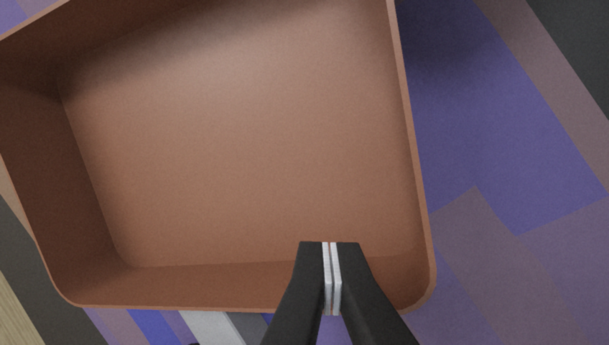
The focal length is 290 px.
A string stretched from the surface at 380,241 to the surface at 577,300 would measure 9.2 centimetres.
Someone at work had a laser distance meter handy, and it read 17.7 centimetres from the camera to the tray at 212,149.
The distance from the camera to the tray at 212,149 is 17.7 centimetres.
